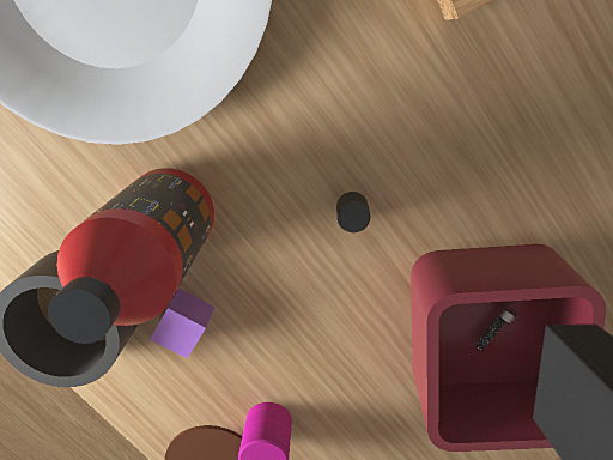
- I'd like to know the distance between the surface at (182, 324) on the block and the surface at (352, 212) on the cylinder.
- roughly 15.4 cm
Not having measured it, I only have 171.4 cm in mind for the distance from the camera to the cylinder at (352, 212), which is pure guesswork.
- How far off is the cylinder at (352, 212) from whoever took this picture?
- roughly 36.2 cm
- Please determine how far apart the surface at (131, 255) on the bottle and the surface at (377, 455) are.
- roughly 31.8 cm
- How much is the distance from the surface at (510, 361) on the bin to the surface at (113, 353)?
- roughly 31.5 cm
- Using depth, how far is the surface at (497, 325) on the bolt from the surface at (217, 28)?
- roughly 29.8 cm
